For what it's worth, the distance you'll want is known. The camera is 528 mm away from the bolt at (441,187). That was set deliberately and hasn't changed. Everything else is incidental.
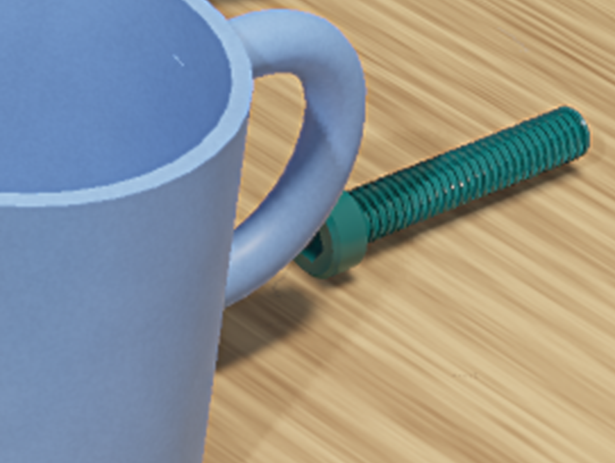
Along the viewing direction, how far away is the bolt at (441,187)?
528 mm.
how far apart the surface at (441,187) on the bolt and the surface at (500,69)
48 mm.
